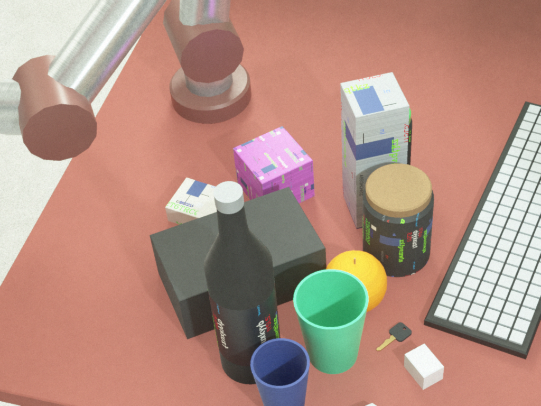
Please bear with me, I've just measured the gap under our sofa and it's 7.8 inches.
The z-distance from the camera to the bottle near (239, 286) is 43.5 inches.
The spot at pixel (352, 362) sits 49 inches from the camera.
